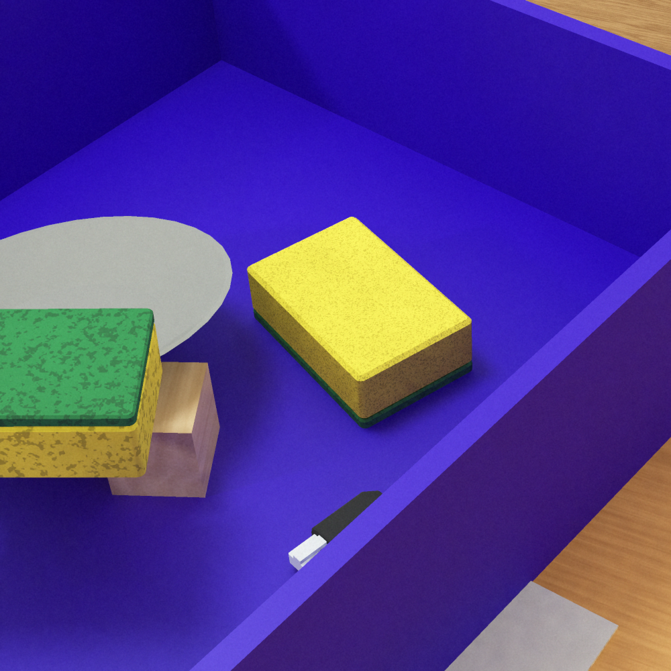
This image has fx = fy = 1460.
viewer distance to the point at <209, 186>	82.3 centimetres
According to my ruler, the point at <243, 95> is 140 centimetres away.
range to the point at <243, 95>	140 centimetres
